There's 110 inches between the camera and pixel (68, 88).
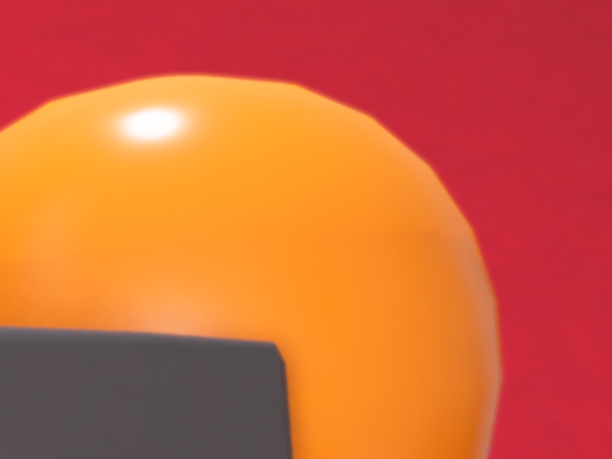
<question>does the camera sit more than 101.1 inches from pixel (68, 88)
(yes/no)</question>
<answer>yes</answer>
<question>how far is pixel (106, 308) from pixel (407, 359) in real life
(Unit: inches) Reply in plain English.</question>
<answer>I get 1.6 inches.</answer>
